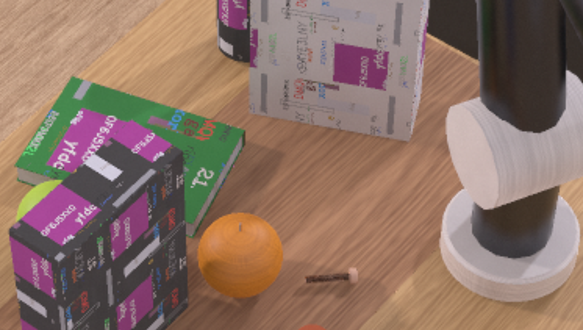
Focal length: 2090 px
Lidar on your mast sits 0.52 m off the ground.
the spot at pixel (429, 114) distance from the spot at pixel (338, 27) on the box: 0.18 m.
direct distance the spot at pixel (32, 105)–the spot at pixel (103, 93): 1.15 m.
